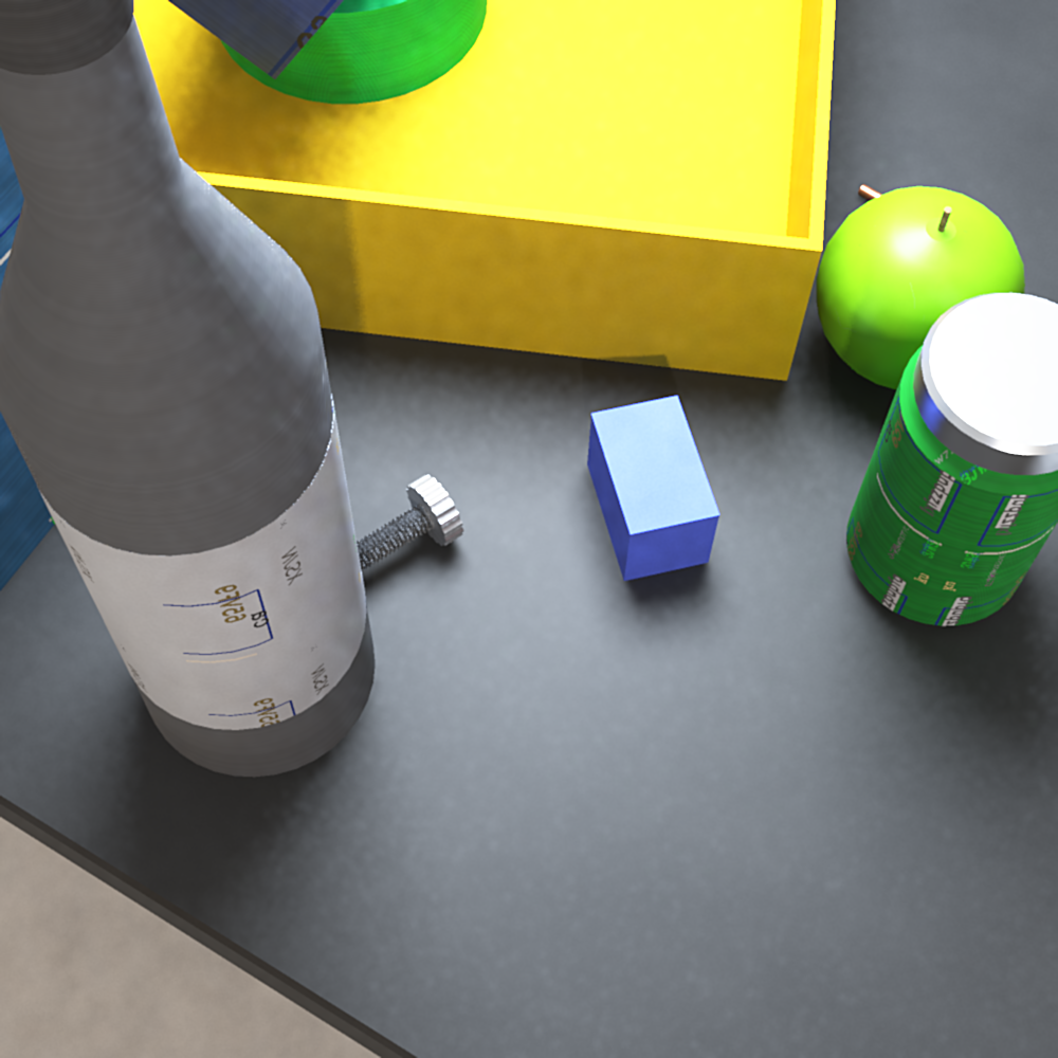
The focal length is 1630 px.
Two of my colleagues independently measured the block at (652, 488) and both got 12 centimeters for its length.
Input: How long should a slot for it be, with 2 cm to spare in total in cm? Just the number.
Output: 14
